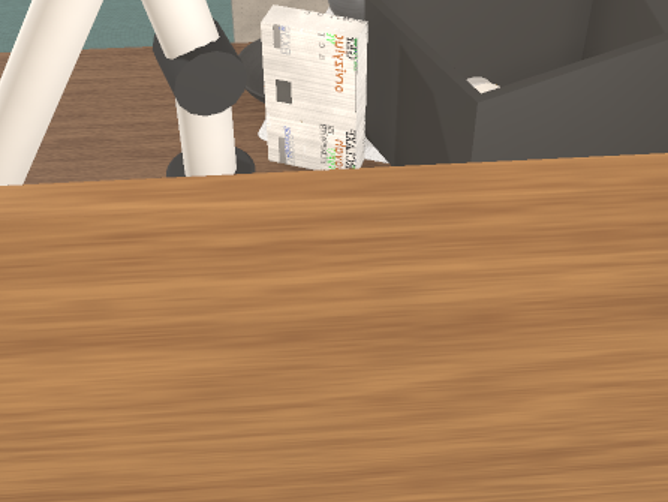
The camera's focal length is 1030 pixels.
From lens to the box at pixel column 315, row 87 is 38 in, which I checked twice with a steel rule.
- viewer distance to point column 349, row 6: 46.9 in
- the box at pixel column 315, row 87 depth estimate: 38 in
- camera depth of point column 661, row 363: 17.9 in
